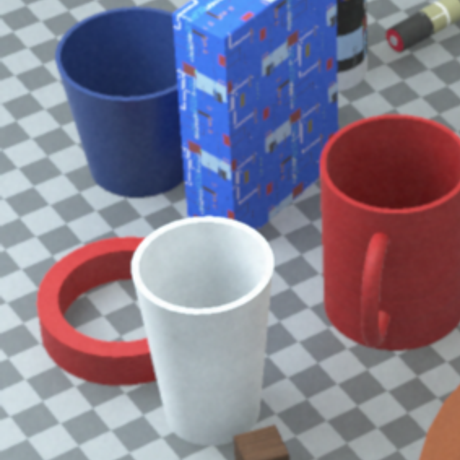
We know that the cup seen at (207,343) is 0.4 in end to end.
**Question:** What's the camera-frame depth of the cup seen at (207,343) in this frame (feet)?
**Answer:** 4.5 ft

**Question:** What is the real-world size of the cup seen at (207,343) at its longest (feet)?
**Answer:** That 0.4 in doesn't fit this picture. I'd estimate 0.4 ft.

